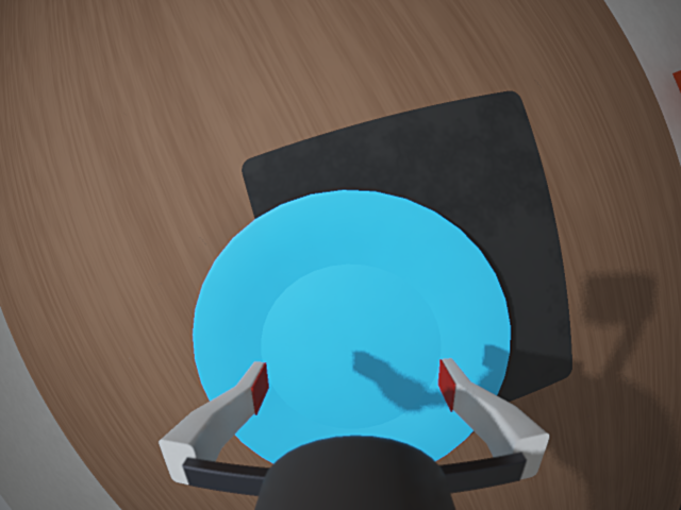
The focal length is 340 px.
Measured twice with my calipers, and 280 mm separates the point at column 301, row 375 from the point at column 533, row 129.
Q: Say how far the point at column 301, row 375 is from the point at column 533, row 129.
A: Using the given value, 280 mm.
